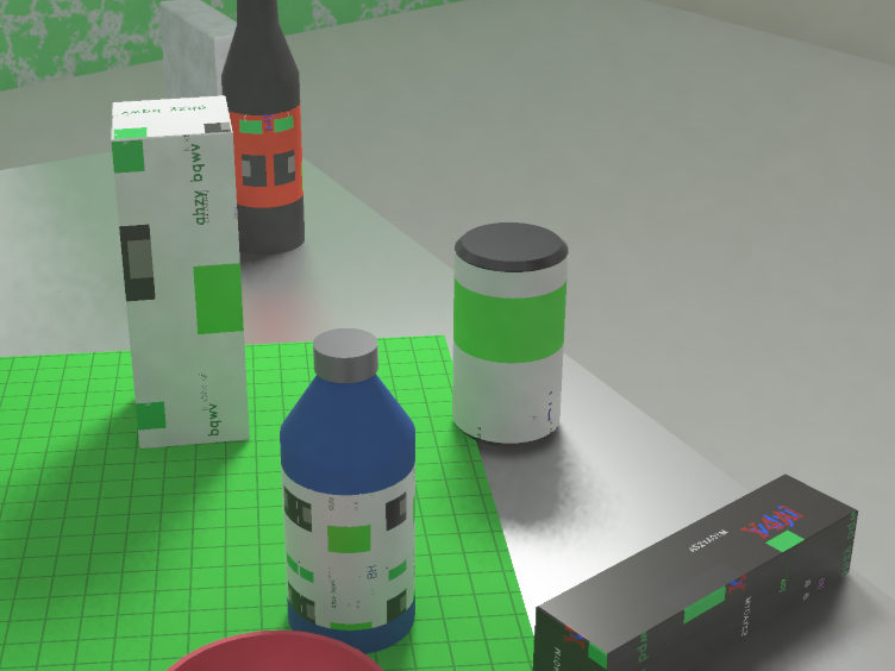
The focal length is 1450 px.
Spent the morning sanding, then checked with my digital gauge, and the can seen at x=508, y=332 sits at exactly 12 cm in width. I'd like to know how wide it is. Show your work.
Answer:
True span = 12.0 cm (from the question)
There's nothing to calculate: the width is 12.0 cm.
